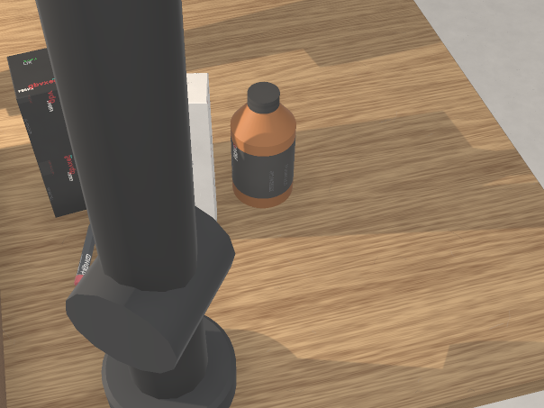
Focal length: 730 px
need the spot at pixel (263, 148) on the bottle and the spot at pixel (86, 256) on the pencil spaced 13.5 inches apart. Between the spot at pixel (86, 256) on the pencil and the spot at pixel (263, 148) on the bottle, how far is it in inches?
7.8 inches
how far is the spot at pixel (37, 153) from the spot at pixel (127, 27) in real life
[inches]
15.4 inches
